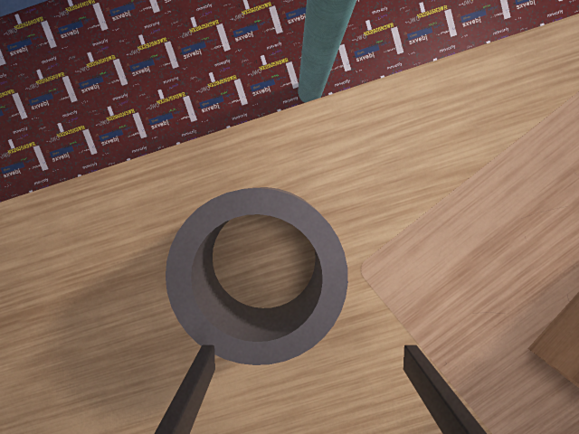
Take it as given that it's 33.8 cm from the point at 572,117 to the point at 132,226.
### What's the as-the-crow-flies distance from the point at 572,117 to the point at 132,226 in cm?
The stated value is 33.8 cm.

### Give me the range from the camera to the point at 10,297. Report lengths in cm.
23.3 cm.

